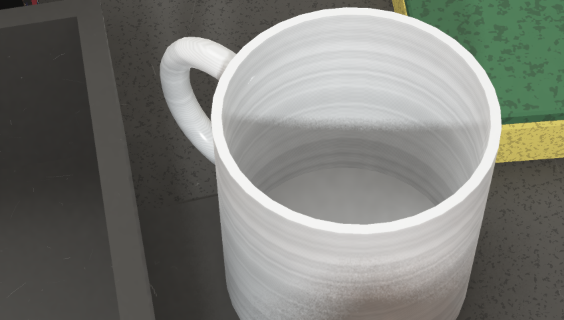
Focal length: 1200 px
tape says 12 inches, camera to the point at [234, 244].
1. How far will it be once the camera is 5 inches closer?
7 inches
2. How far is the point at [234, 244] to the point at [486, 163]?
approximately 3 inches
